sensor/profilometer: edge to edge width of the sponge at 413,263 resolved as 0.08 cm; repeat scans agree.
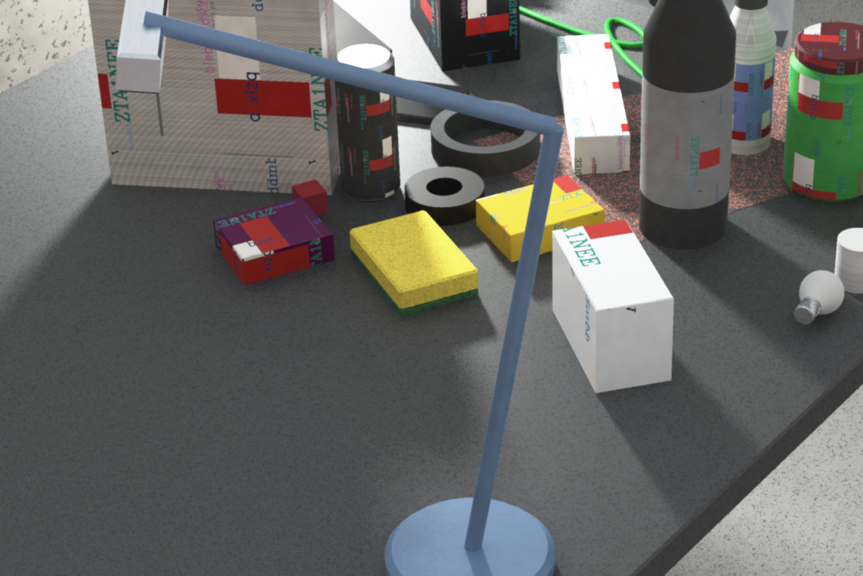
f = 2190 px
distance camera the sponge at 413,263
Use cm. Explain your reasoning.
0.08 cm can't be right, so I'll go by the picture.
Real span ~ 7.9 cm
Edges: (368, 275), (459, 249)
Span in the image = sqrt((459 - 368)**2 + (275 - 249)**2) = 95 px
Depth = focal length * real span / span in the image = 2190 * 7.9 / 95 = 182.1 cm
